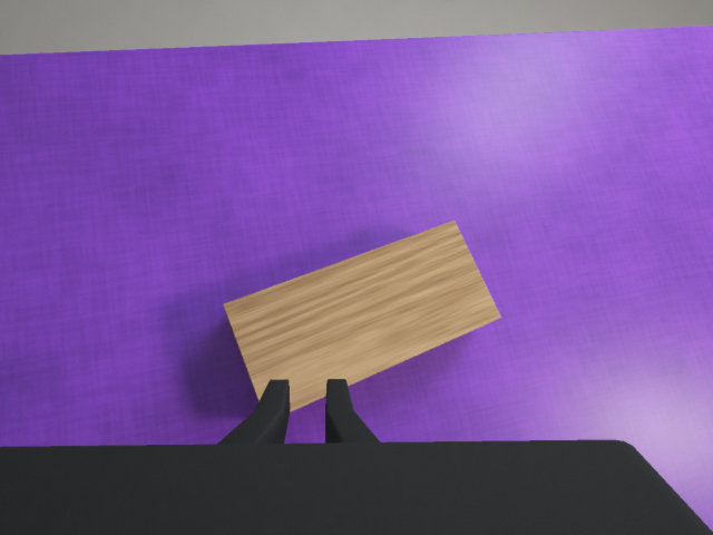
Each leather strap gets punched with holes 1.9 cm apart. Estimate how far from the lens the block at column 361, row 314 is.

22.3 cm

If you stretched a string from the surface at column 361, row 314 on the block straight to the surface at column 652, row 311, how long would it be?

19.3 cm

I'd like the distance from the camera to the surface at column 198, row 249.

24.6 cm

